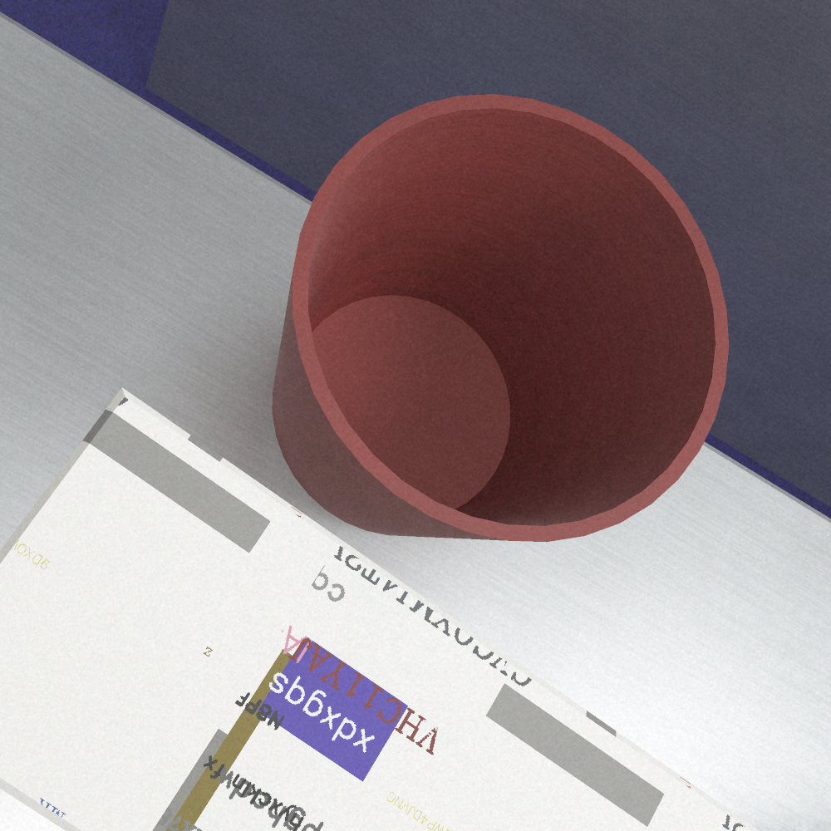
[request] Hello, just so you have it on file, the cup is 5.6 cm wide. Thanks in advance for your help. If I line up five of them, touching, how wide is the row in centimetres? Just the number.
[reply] 28
